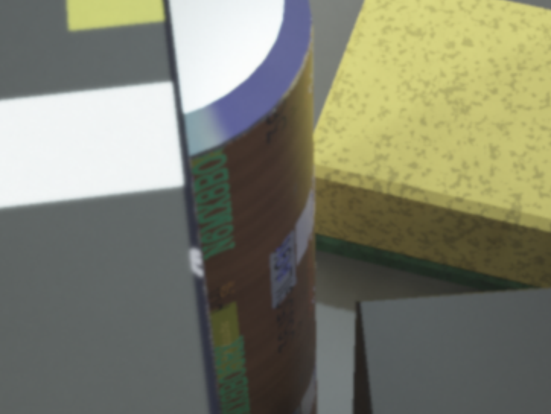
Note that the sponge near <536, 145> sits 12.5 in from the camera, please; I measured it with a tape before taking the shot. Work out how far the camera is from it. 12.5 in
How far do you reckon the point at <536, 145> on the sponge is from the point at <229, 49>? 5.3 in
